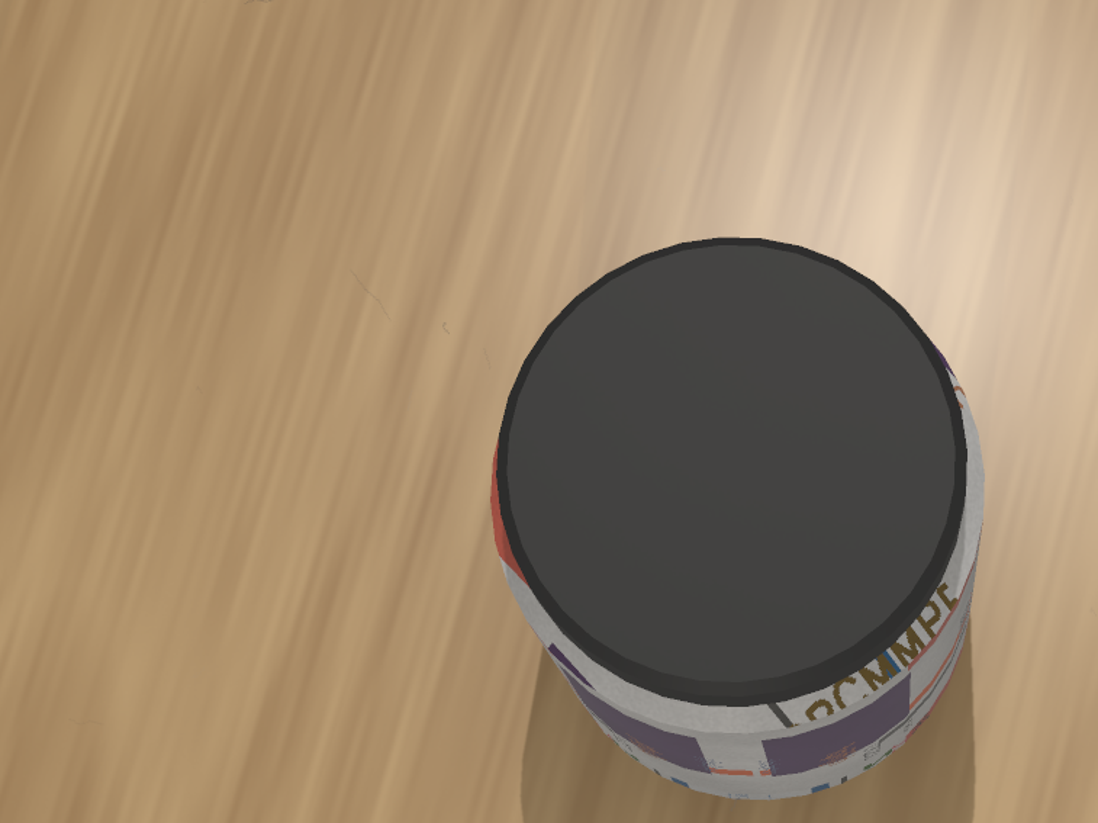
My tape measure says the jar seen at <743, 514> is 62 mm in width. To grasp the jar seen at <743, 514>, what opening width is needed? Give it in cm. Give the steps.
Real size ≈ 6.2 cm (as stated)
No estimate is needed, so the answer is 6.2 cm.
